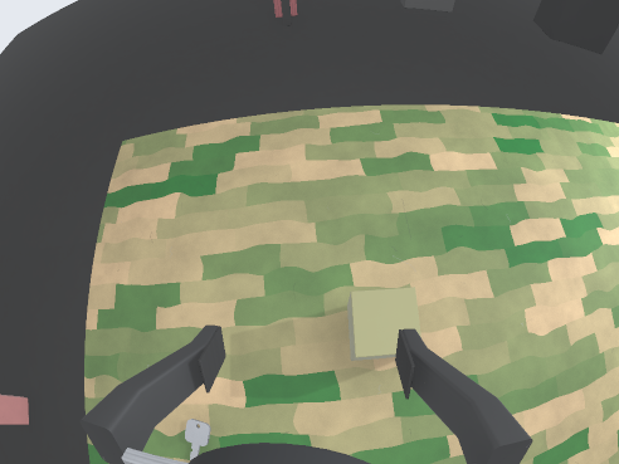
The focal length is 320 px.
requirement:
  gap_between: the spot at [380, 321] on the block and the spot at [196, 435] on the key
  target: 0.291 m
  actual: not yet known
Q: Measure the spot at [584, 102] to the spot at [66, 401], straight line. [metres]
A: Roughly 3.204 m.
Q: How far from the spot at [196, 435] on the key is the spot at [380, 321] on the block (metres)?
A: Roughly 0.201 m.
